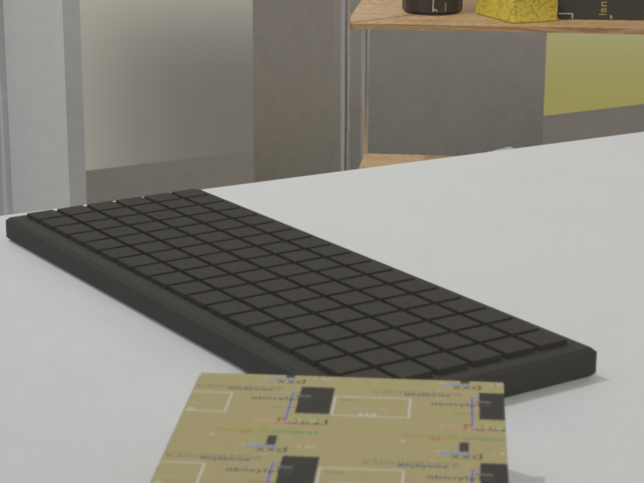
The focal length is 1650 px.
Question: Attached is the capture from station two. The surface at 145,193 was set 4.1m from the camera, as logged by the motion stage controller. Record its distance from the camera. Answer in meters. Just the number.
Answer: 4.1

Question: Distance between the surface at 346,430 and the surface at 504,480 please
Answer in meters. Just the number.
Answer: 0.057

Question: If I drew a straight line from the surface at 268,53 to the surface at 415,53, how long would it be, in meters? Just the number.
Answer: 0.286

